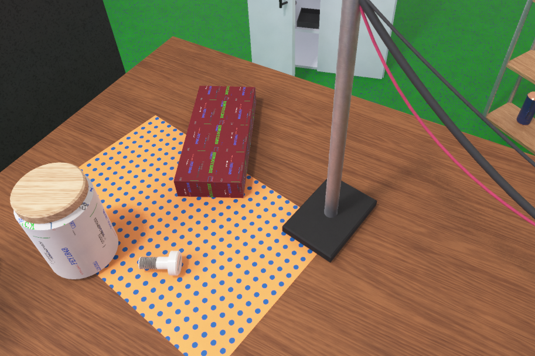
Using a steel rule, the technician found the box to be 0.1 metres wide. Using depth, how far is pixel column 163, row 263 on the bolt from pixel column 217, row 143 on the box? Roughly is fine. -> 0.2 metres
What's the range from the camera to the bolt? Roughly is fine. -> 0.59 metres from the camera.
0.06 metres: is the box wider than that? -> yes
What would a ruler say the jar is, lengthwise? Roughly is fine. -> 0.15 metres.
